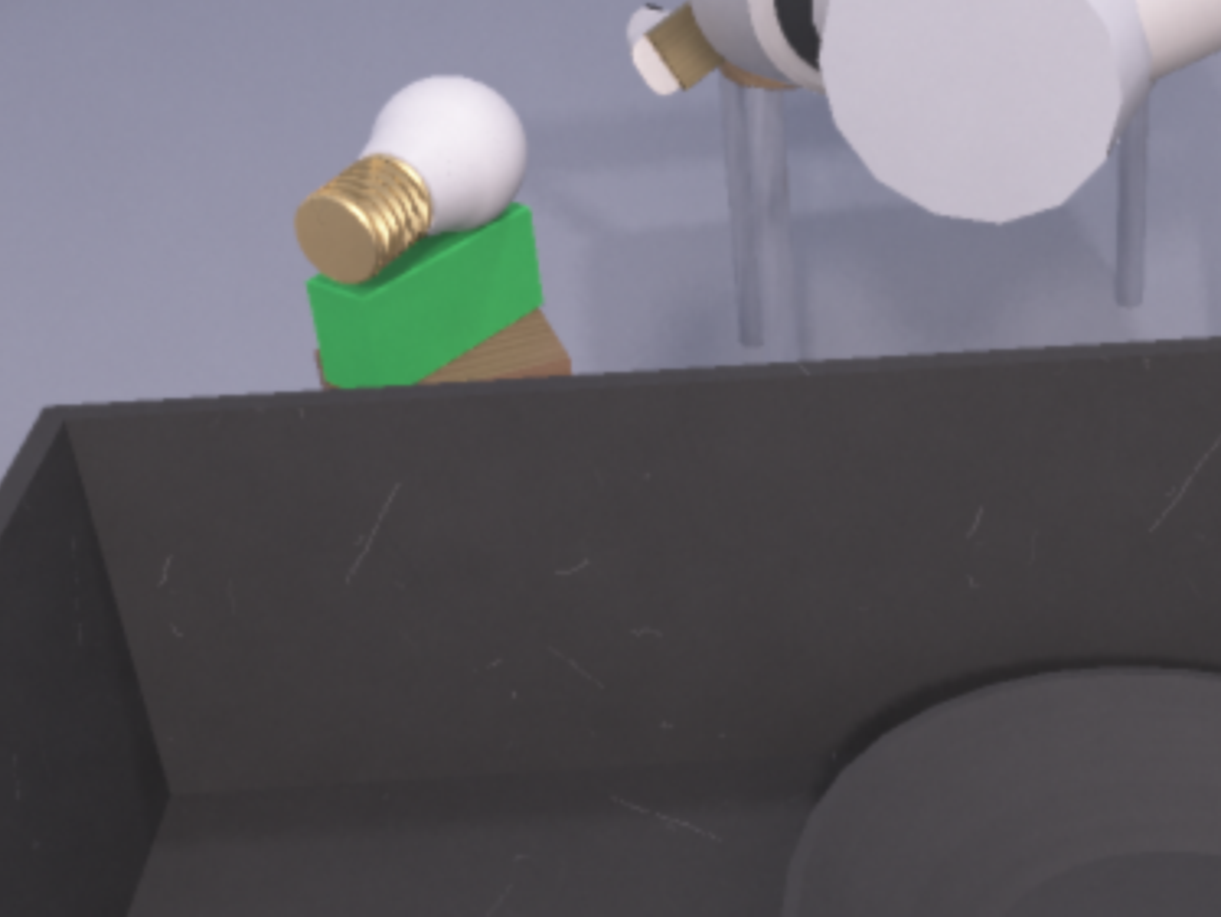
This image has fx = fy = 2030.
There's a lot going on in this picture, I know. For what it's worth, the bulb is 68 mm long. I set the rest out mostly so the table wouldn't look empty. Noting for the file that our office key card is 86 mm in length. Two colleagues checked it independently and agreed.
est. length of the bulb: 68 mm
